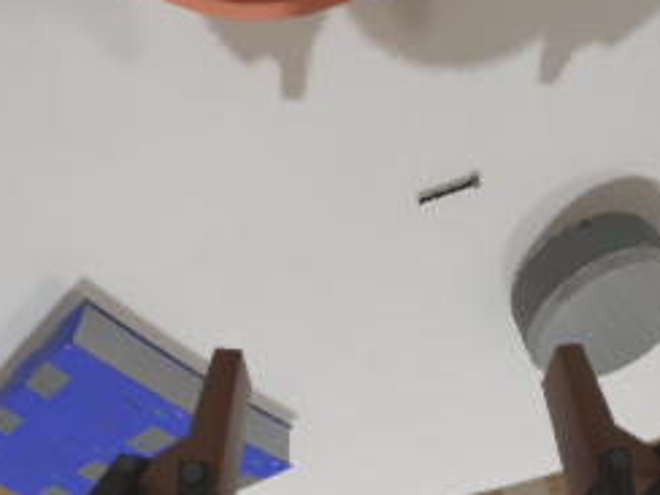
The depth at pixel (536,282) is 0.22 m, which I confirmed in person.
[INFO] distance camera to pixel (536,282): 0.22 m
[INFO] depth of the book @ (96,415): 0.25 m
